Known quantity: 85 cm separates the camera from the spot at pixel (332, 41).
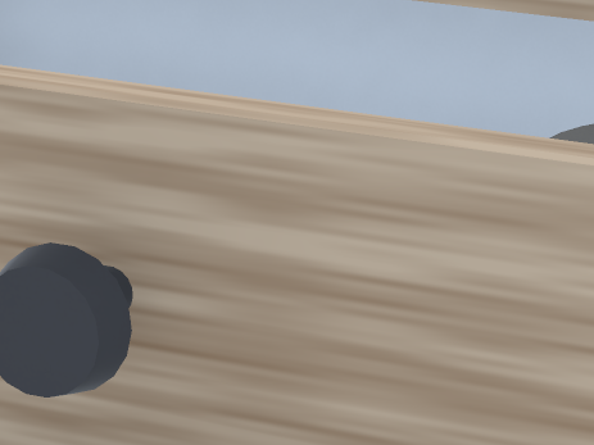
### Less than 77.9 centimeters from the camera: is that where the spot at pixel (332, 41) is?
No.

